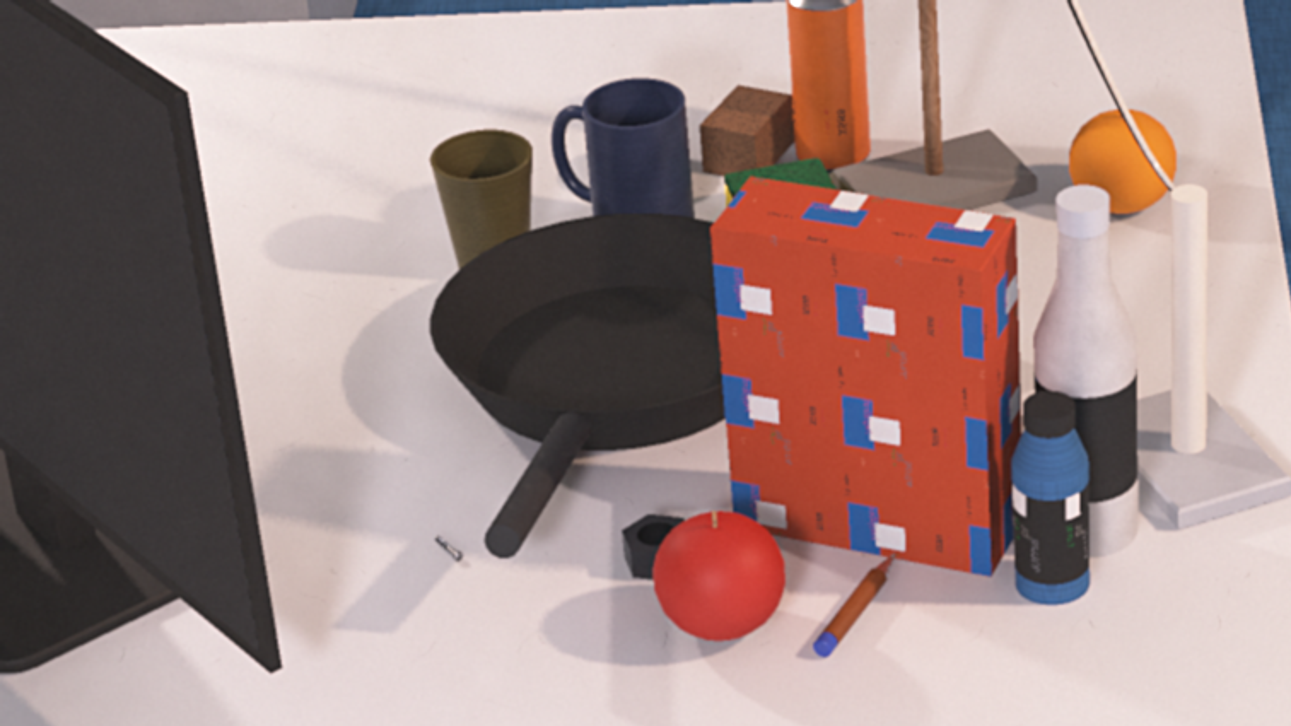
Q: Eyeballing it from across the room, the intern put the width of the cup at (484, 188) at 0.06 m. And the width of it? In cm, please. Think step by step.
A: Distance ≈ 253.6 cm
Edge pixels: (443, 205), (532, 181)
Apparent span = √((532 − 443)² + (205 − 181)²) = 92 px
Focal length ≈ 3810 px
Real span = distance × apparent span / focal length = 253.6 × 92 / 3810 = 6.1 cm
